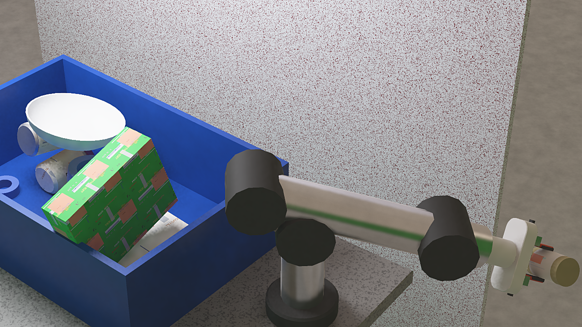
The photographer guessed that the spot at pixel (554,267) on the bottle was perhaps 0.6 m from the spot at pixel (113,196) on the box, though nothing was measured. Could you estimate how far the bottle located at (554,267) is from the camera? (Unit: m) 1.83
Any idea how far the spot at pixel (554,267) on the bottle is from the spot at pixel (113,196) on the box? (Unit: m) 0.73
